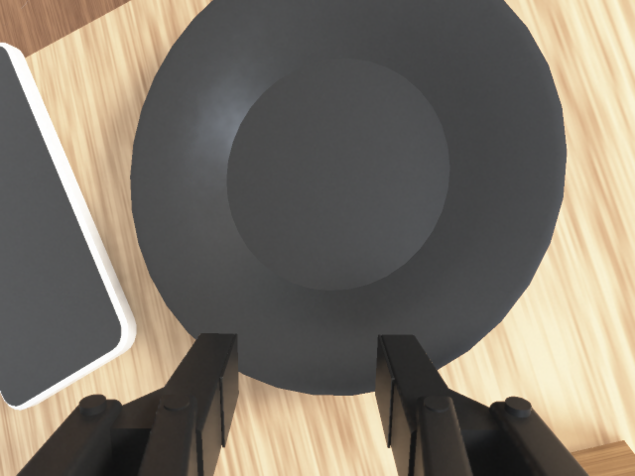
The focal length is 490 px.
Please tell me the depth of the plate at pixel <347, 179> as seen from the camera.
0.175 m
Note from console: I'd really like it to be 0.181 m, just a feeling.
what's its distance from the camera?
0.175 m
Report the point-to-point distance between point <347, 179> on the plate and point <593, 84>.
0.084 m
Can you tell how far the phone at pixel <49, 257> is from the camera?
0.213 m
